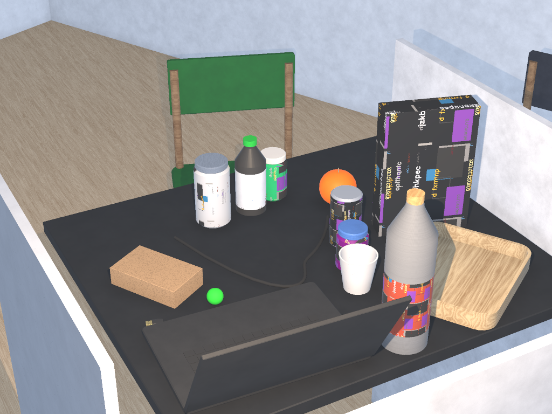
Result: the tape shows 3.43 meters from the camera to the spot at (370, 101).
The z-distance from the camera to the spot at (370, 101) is 3.43 meters.
